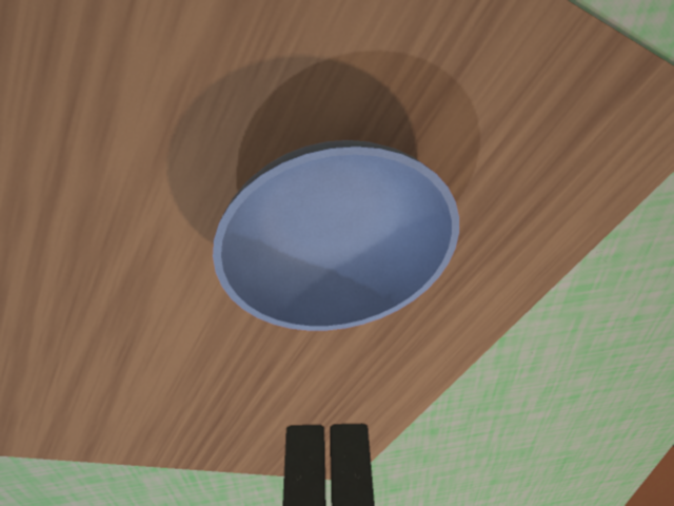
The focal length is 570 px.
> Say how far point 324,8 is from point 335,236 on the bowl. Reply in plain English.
I get 97 mm.
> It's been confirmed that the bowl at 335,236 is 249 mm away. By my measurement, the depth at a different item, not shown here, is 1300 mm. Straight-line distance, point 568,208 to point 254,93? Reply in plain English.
157 mm
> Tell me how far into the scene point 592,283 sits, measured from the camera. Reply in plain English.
Depth: 315 mm.
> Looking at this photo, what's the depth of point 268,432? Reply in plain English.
Depth: 364 mm.
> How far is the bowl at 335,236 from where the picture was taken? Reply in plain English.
Using the given value, 249 mm.
